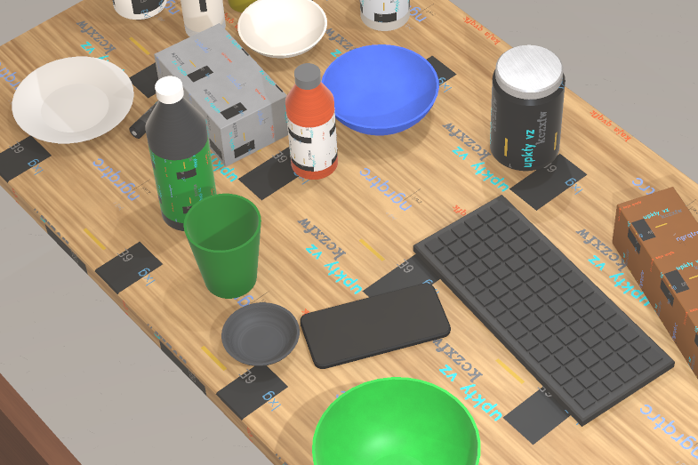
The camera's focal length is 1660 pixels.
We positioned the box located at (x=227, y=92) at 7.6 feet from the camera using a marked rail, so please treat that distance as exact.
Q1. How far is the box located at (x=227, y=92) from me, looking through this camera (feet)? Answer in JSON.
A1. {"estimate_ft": 7.6}

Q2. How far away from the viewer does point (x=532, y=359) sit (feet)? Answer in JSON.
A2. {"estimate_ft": 6.8}

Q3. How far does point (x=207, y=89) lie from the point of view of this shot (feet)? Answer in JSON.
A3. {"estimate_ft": 7.6}

